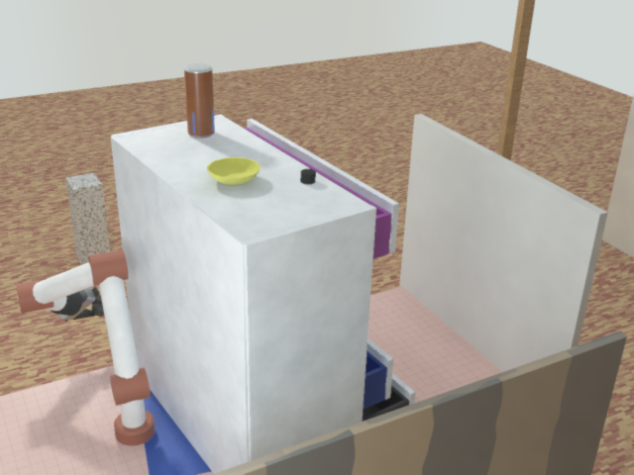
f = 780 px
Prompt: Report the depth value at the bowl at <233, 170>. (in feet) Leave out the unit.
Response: 4.5

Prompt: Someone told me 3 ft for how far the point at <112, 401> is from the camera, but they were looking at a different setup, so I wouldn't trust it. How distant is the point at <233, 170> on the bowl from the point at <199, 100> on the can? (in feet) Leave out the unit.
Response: 0.6

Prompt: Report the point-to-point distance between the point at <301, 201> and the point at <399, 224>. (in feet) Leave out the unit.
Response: 9.1

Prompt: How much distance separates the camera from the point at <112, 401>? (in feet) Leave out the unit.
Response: 5.5

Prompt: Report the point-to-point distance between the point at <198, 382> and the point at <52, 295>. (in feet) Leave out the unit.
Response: 1.2

